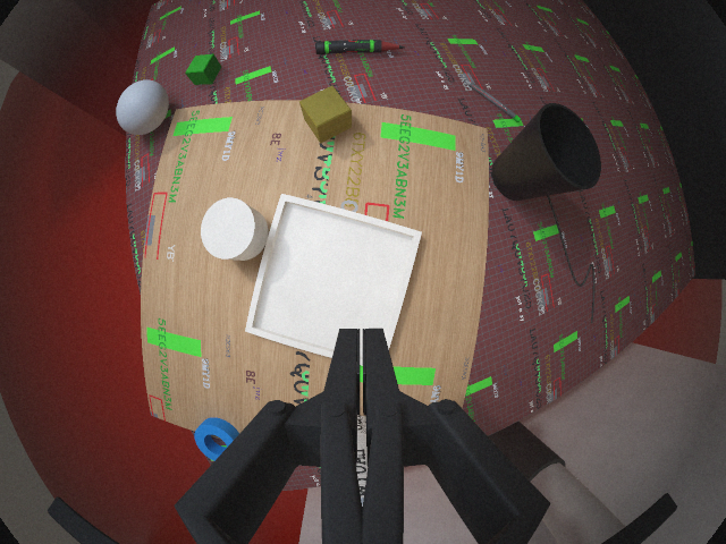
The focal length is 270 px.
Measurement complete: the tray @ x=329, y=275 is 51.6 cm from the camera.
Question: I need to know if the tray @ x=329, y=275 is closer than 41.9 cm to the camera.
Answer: no

